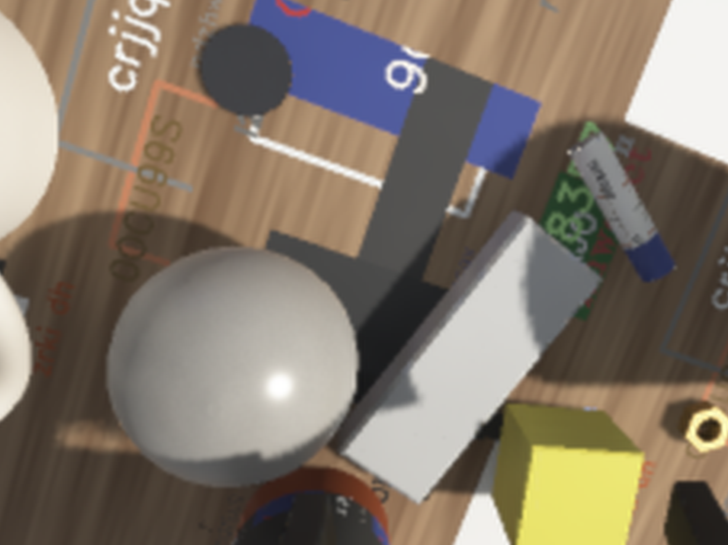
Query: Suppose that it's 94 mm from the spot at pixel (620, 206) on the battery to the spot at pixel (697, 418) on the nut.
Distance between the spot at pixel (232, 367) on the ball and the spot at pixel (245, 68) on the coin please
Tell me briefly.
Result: It comes to 108 mm.
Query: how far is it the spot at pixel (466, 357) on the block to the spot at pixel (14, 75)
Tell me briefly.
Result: I get 166 mm.
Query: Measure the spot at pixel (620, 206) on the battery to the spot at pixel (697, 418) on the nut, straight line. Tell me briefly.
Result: I get 94 mm.
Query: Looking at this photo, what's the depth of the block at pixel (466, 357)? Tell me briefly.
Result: It's 235 mm away.
